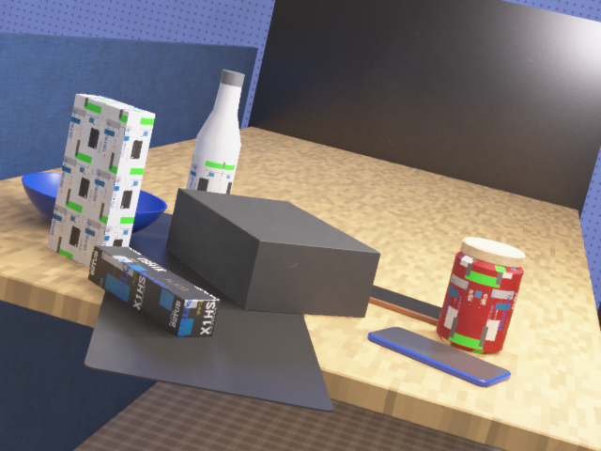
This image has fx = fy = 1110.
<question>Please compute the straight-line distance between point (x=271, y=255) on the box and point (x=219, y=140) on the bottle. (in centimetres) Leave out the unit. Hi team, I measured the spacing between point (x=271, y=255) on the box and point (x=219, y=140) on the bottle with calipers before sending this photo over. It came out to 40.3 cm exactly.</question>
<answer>40.3</answer>
